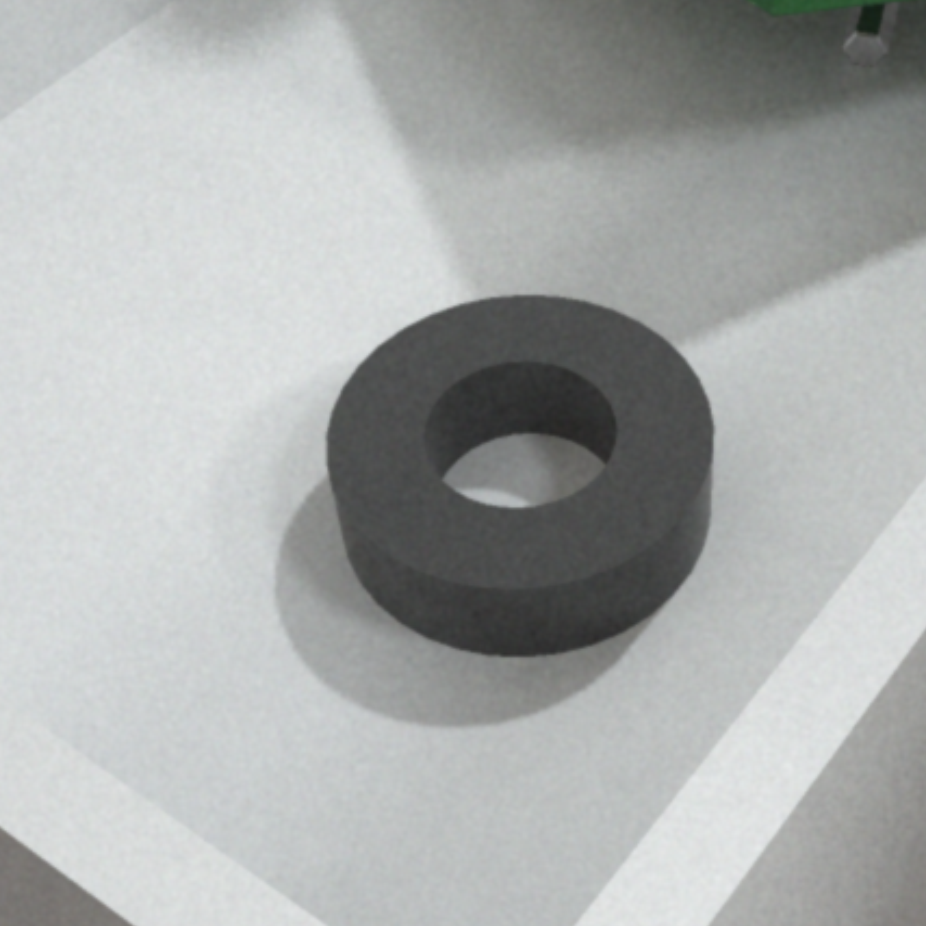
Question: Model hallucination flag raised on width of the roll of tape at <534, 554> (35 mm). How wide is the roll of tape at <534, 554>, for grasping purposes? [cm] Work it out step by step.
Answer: Distance from the camera ≈ 29.5 cm
Edge pixels: (330, 476), (712, 476)
Apparent span = 712 - 330 = 382 px
Focal length ≈ 1810 px
True span = distance from the camera · apparent span / focal length = 29.5 · 382 / 1810 = 6.2 cm
